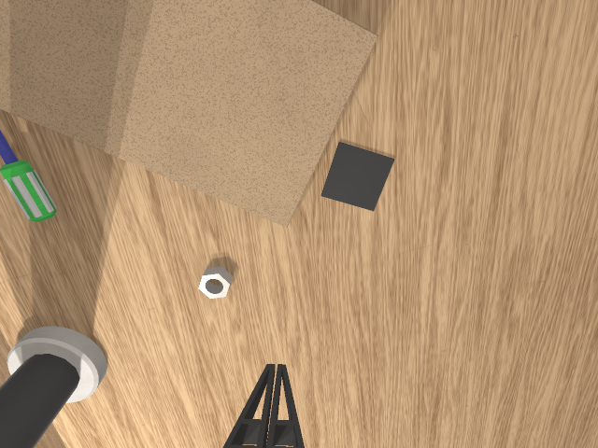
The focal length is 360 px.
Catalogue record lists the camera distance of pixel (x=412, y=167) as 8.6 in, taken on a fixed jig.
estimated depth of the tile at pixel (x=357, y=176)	8.7 in
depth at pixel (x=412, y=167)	8.6 in
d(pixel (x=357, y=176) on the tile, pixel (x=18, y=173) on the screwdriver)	7.8 in
